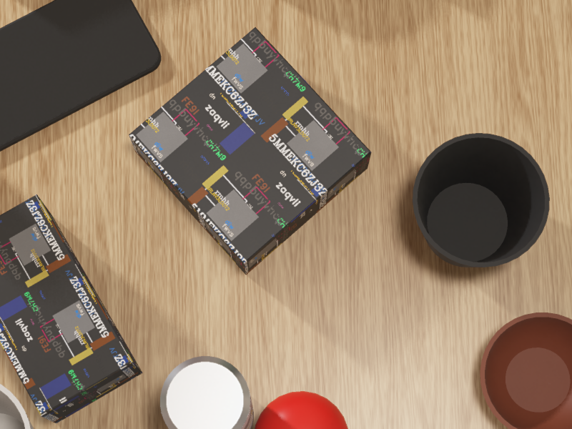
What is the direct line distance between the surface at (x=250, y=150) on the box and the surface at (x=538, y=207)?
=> Around 0.191m.
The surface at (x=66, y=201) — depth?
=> Around 1.087m.
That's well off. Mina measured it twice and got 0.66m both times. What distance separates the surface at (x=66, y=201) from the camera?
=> 0.66m.
